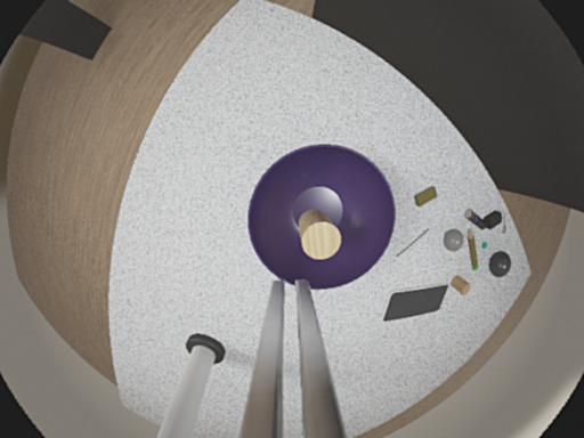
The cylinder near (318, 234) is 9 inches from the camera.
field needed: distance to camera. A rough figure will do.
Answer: 9 inches.
